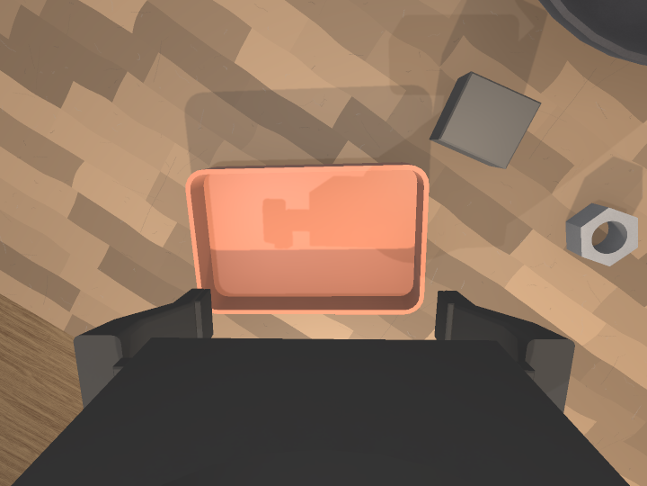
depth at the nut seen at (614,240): 23.8 centimetres.
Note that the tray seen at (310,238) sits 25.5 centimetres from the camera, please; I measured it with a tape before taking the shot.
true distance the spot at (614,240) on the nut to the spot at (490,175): 8.6 centimetres.
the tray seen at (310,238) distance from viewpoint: 25.5 centimetres.
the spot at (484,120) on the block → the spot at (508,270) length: 10.4 centimetres.
